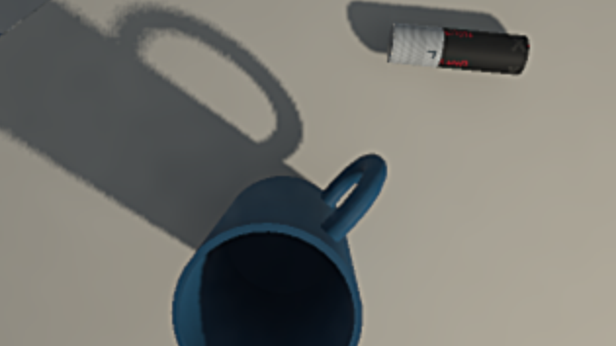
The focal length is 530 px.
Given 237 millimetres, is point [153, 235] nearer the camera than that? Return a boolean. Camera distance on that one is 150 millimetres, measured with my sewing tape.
True.

